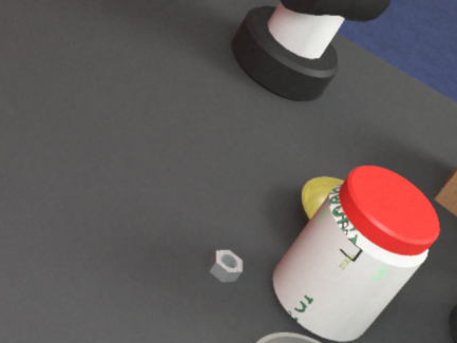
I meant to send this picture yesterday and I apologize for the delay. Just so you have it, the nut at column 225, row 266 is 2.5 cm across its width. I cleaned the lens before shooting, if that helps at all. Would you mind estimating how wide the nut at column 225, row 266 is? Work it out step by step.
True span = 2.5 cm (your figure)
So the width is 2.5 cm.
